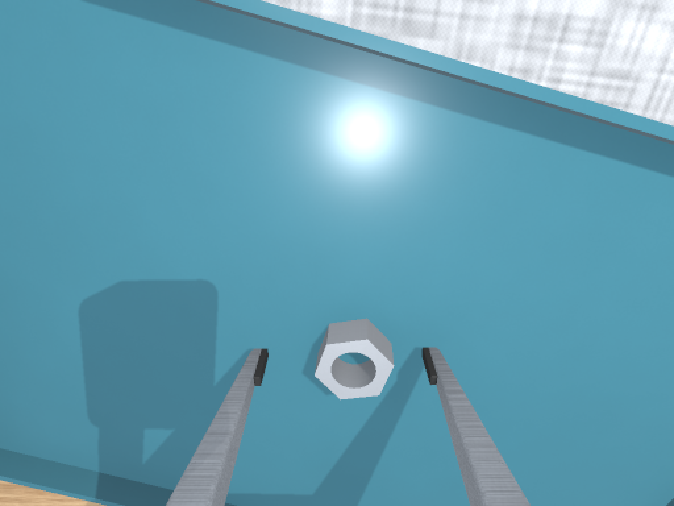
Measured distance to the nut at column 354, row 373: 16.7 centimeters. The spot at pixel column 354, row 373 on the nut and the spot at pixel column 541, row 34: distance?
14.3 centimeters
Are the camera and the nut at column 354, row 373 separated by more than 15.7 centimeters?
yes
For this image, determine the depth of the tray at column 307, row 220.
14.7 centimeters
